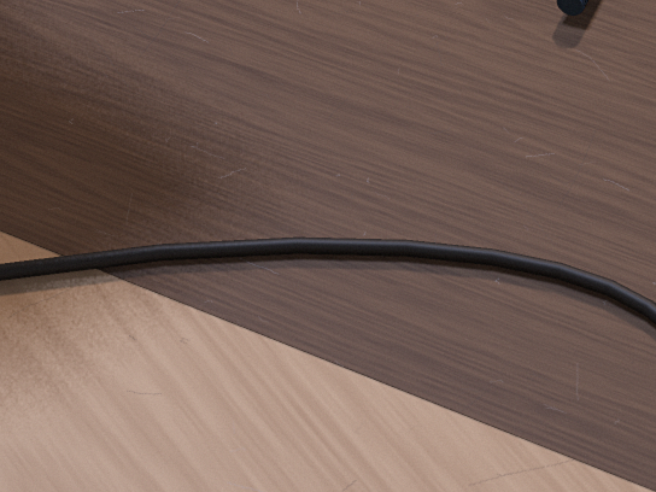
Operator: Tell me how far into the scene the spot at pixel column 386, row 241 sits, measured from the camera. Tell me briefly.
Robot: The range from the camera to the spot at pixel column 386, row 241 is 75.1cm.
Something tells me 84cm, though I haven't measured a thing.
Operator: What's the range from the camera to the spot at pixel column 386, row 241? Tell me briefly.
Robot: In camera coordinates, the spot at pixel column 386, row 241 has a depth of 75.1cm.
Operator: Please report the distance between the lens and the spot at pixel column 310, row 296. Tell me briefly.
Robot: The camera sees the spot at pixel column 310, row 296 at a depth of 74.4cm.
